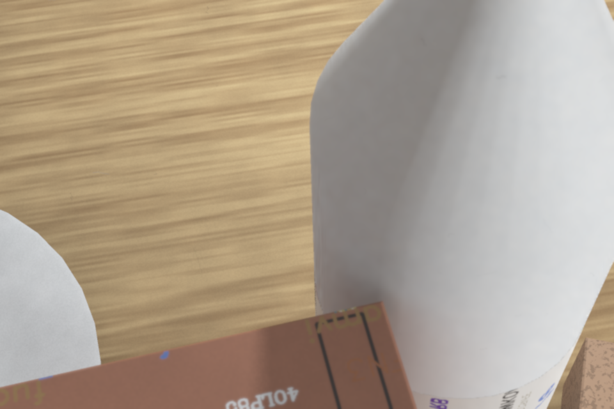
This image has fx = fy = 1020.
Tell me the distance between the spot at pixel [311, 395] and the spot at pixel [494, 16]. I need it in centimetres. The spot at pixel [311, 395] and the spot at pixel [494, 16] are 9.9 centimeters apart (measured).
9.9
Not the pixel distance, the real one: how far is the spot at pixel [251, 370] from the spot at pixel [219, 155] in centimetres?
30.6
